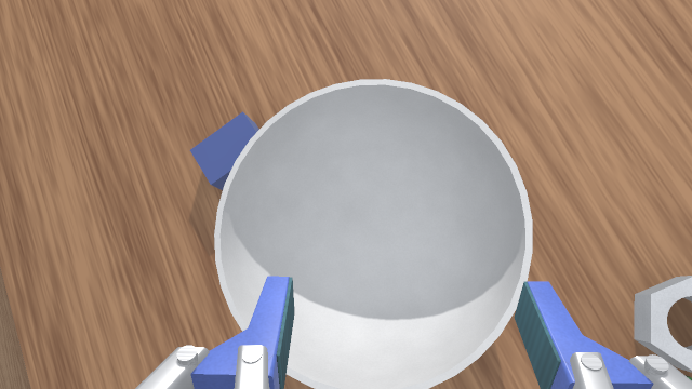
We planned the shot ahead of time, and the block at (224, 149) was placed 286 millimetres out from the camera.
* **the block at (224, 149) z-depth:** 286 millimetres.
